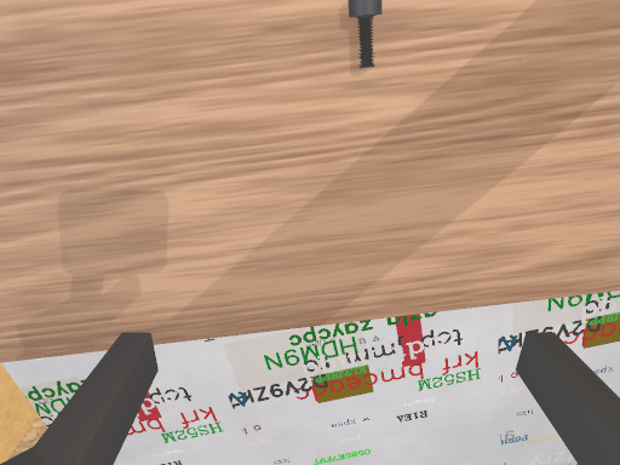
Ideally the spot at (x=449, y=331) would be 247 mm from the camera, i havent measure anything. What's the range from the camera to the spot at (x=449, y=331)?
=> 274 mm
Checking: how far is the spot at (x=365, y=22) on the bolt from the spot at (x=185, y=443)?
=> 313 mm
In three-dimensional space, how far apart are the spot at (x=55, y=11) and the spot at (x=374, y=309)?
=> 234 mm
